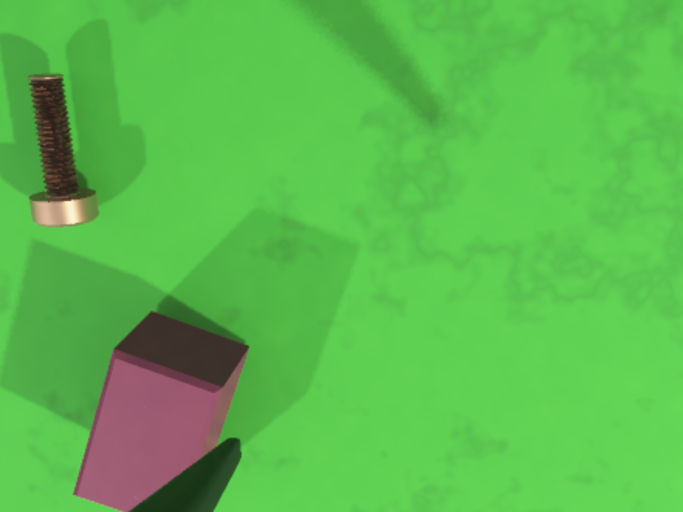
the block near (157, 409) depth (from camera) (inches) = 9
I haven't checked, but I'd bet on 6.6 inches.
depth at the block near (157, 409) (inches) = 9
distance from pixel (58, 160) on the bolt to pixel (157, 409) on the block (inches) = 2.5
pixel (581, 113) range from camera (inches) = 8.7
